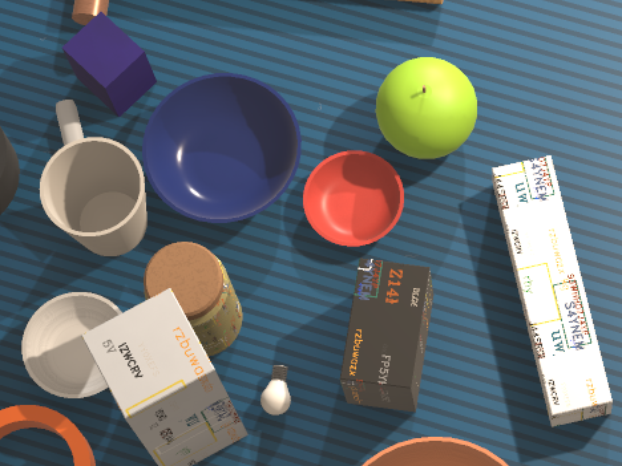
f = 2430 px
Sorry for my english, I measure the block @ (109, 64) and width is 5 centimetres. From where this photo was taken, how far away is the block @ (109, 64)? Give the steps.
Physical size = 5.0 cm (from the question)
Edge pixels: (78, 31), (141, 94)
Size in the image = sqrt((141 - 78)**2 + (94 - 31)**2) = 89 px
Depth = focal length * physical size / size in the image = 2430 * 5.0 / 89 = 136.5 cm
